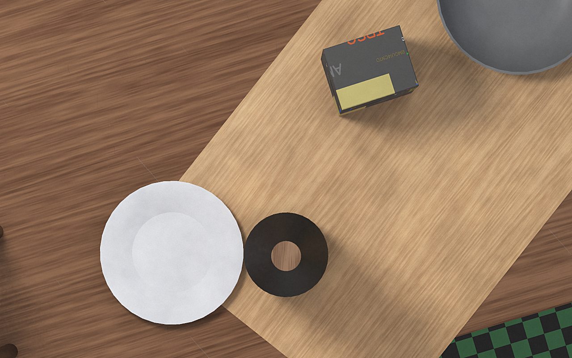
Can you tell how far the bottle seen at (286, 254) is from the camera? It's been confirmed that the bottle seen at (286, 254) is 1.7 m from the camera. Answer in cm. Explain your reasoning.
Depth ≈ 170.0 cm, as given
Answer: 170.0 cm
